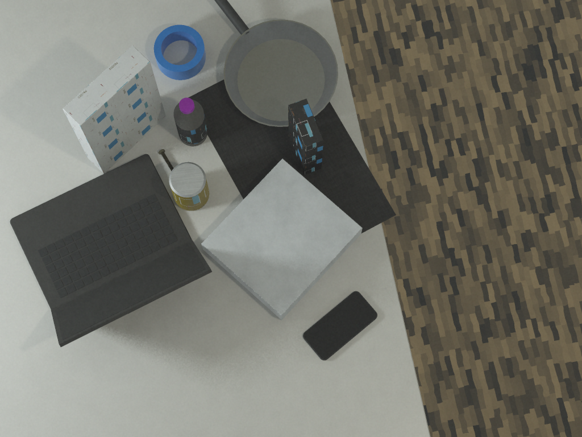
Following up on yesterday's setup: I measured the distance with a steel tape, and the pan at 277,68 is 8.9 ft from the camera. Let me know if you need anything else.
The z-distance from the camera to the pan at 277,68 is 8.9 ft.
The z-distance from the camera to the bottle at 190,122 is 8.4 ft.
